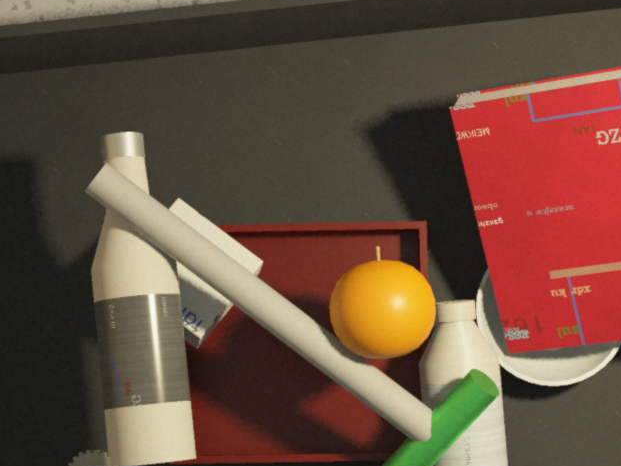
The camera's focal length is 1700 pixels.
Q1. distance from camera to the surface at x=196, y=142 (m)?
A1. Estimated at 1.309 m.

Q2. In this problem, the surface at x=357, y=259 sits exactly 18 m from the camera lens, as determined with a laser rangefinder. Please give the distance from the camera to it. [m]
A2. That 18 m doesn't fit this picture. I'd estimate 1.294 m.

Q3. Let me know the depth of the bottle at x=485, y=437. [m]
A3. Estimated at 1.207 m.

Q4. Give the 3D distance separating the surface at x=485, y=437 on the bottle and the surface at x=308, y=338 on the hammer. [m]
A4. Around 0.149 m.

